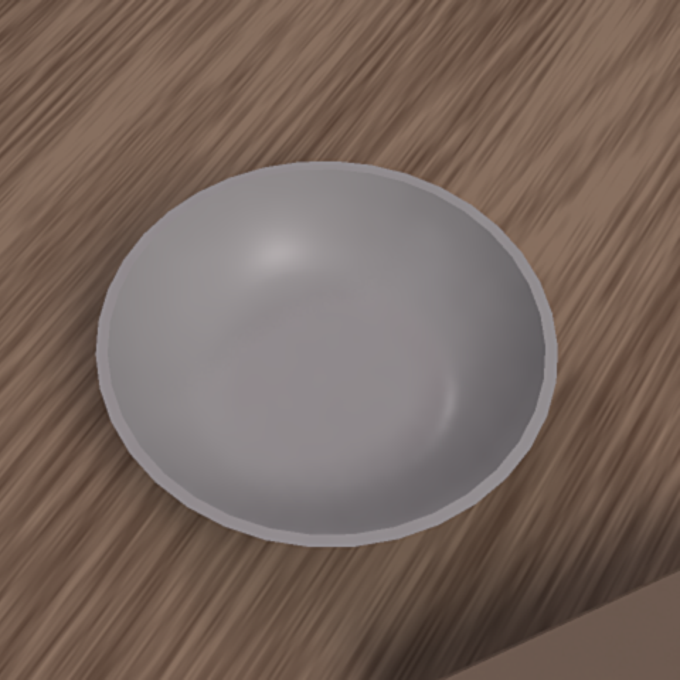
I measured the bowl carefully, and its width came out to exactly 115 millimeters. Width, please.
115 millimeters
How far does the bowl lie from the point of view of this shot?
329 millimeters
